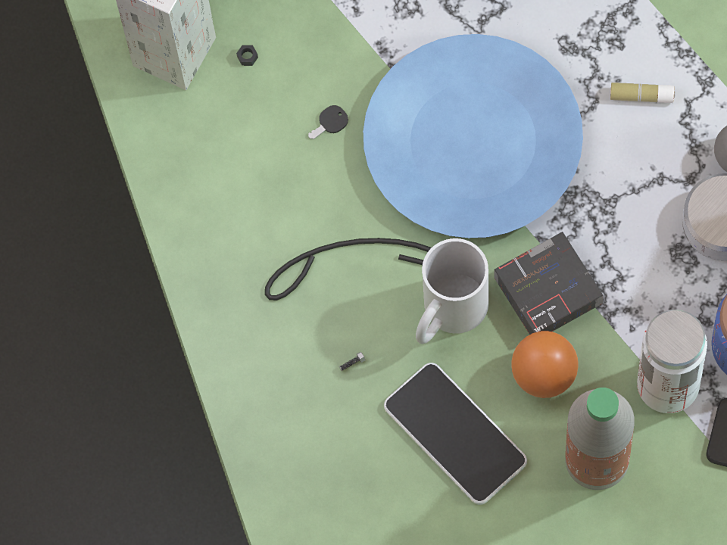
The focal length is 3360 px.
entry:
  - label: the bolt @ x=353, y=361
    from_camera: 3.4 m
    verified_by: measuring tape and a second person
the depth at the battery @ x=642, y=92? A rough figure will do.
About 3.5 m.
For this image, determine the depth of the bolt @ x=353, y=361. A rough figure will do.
3.4 m.
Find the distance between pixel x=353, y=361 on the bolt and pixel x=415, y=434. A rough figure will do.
About 0.1 m.
